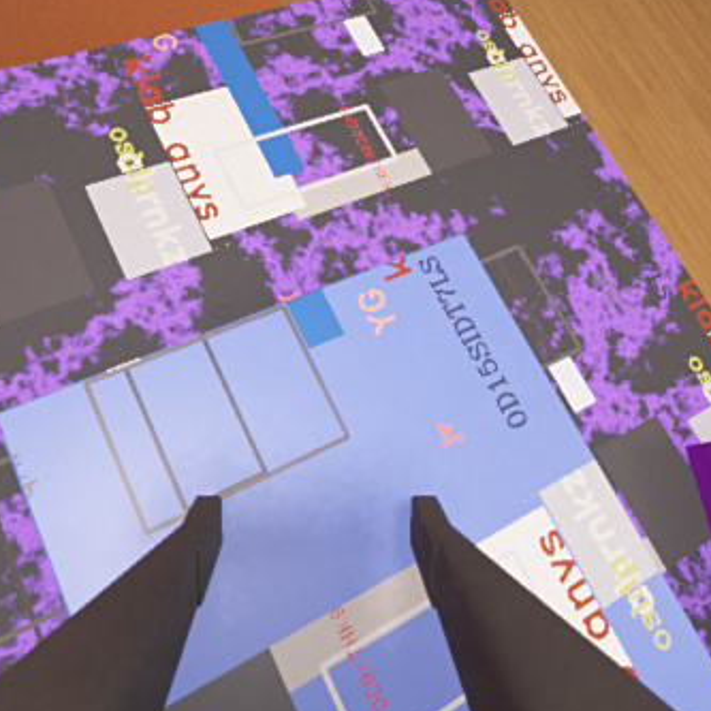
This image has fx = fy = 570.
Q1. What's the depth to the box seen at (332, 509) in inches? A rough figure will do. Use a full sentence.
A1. The camera depth at the box seen at (332, 509) is 7 inches.

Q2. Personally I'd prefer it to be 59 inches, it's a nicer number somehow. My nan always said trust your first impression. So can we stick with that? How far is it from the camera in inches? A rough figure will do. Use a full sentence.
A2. The camera sees the box seen at (332, 509) at a depth of 7 inches.

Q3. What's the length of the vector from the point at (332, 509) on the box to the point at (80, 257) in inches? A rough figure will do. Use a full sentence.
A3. The segment joining the point at (332, 509) on the box and the point at (80, 257) has a length of 6 inches.

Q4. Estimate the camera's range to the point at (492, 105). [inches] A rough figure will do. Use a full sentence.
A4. Seen from the camera, the point at (492, 105) lies at a depth of 12 inches.

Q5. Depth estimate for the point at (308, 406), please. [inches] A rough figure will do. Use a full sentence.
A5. The distance from the camera to the point at (308, 406) is 8 inches.

